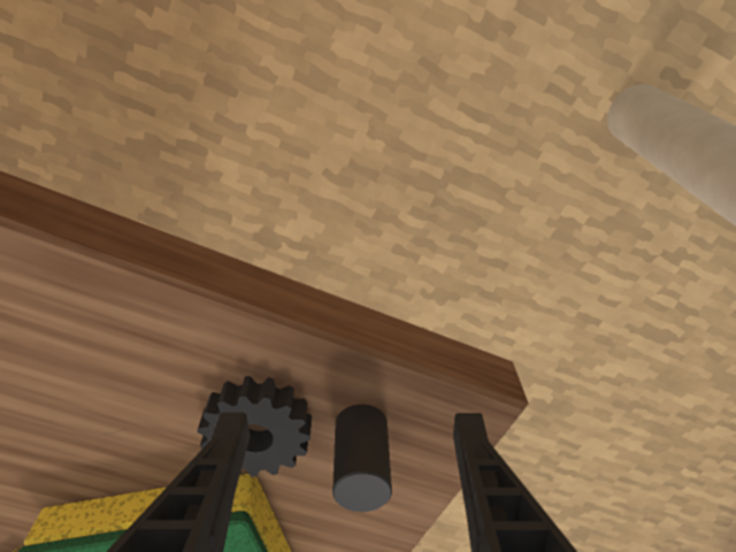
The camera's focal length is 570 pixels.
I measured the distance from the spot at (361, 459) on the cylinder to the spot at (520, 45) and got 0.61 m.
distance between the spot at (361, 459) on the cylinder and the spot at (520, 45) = 0.61 m
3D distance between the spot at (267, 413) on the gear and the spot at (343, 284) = 0.64 m
